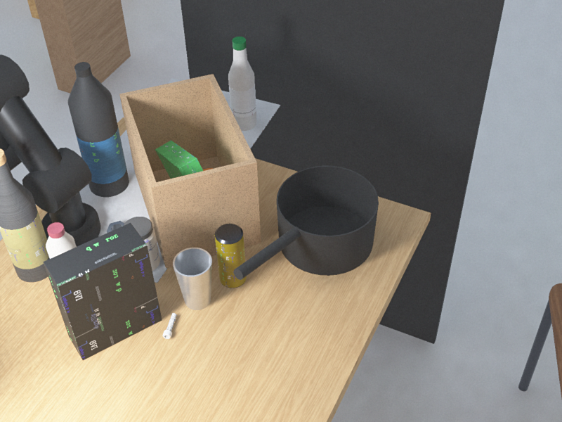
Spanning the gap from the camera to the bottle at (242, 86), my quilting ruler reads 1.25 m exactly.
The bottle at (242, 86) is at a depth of 1.25 m.
